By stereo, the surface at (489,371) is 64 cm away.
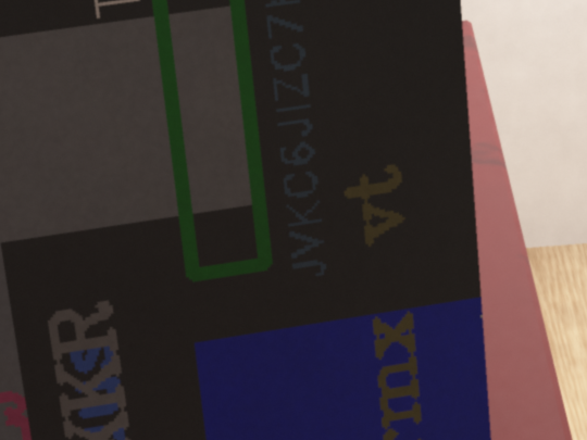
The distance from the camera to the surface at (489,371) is 64 cm.
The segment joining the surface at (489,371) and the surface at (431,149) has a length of 39 cm.
